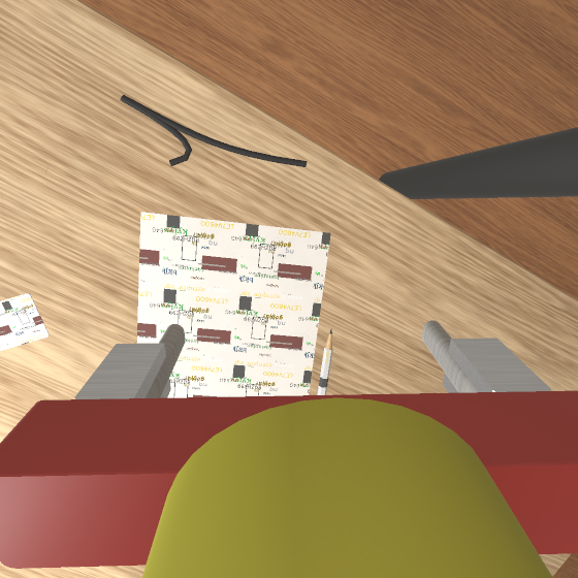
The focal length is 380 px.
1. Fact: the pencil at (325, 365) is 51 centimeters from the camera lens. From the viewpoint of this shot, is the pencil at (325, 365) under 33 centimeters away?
No
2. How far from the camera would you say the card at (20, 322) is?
The depth is 48 centimeters.
